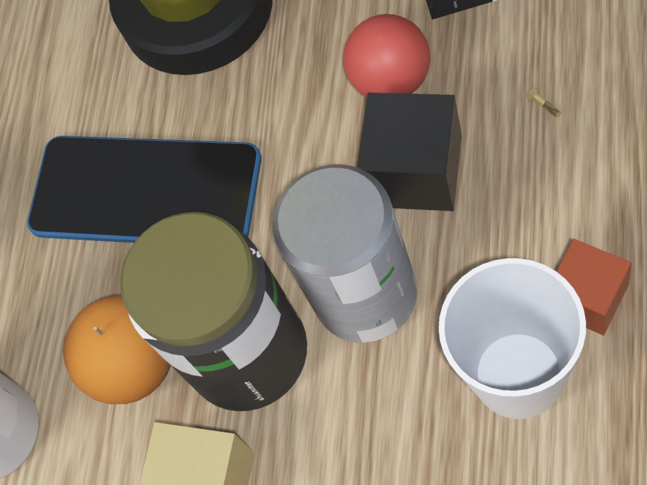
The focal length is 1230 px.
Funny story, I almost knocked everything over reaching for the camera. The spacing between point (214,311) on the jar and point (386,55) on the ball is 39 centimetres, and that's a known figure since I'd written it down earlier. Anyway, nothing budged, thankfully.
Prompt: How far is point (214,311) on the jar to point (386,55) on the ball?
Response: 39 centimetres

